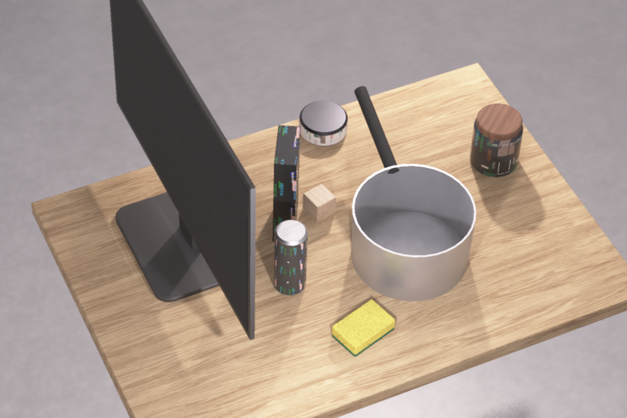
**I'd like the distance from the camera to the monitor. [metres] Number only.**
2.89

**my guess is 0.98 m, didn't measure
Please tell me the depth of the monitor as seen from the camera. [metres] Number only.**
2.89

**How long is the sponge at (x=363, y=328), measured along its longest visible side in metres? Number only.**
0.09

